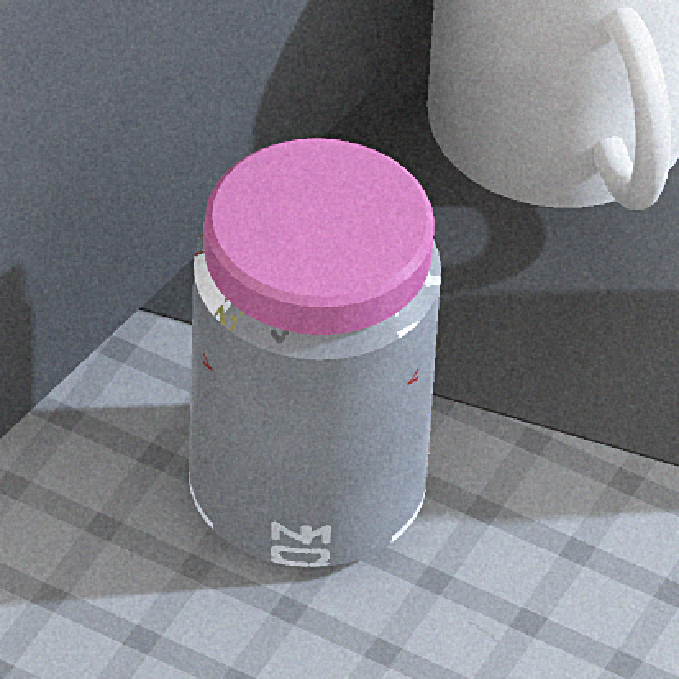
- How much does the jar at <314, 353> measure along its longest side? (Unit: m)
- 0.12 metres.
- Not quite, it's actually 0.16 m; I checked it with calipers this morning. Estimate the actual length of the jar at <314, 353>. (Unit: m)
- 0.16 metres.
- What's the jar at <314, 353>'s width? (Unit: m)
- 0.09 metres.
